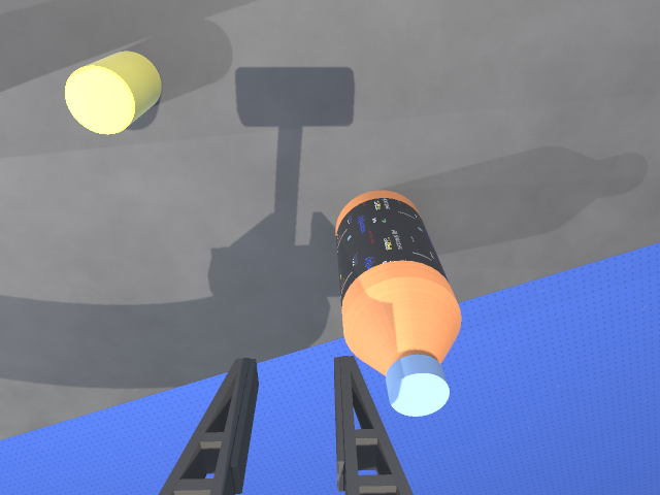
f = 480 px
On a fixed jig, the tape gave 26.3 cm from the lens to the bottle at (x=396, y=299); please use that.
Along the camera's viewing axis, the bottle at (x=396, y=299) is 26.3 cm out.
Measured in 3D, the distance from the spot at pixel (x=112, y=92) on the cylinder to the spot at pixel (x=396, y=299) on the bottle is 19.9 cm.
